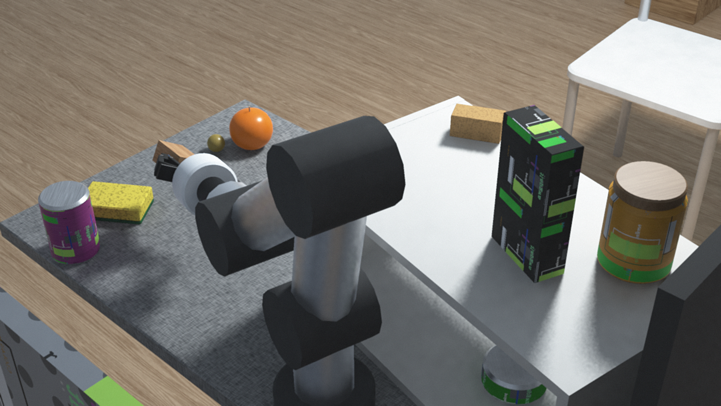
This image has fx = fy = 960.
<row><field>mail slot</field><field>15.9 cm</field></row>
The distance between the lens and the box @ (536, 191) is 103.3 cm.
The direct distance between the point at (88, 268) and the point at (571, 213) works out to 76.7 cm.
